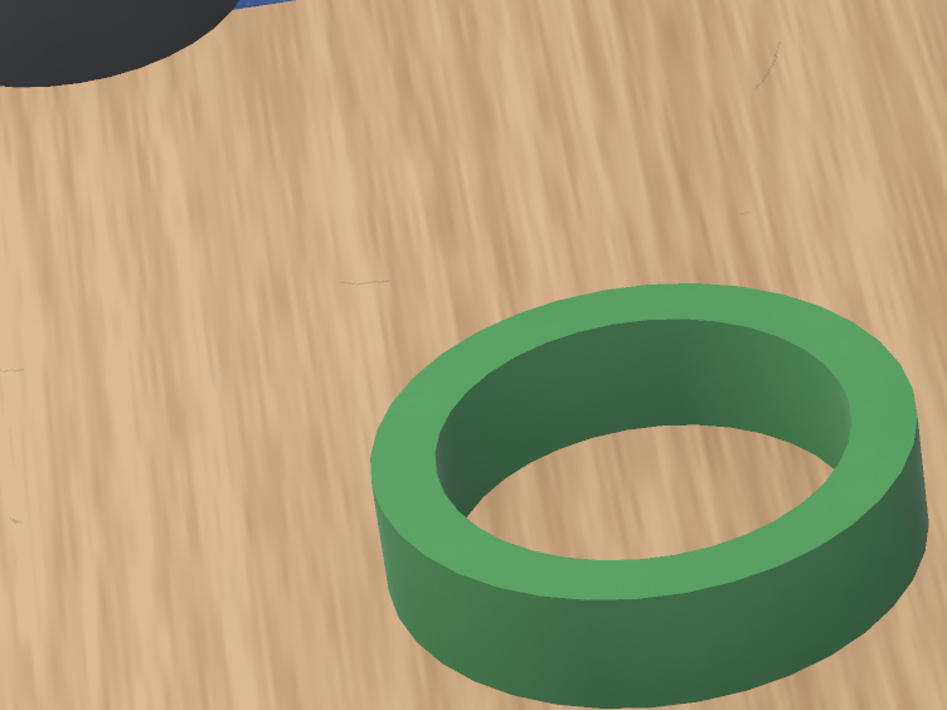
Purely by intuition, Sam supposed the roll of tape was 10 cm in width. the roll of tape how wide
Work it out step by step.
Distance from the camera ≈ 131.8 cm
Endpoints: (380, 529), (922, 462)
Size in pixels = √((922 - 380)² + (529 - 462)²) = 546 px
Focal length ≈ 7340 px
Real size = distance from the camera · size in pixels / focal length = 131.8 · 546 / 7340 = 9.8 cm
